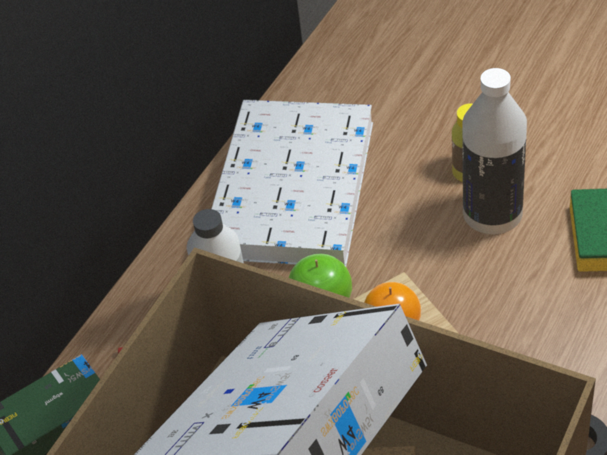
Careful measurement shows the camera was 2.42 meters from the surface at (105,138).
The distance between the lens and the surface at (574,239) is 1.88 meters.
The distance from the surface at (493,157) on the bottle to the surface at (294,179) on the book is 0.35 meters.
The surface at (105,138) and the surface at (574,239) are 0.98 meters apart.
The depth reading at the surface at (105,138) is 2.42 meters.
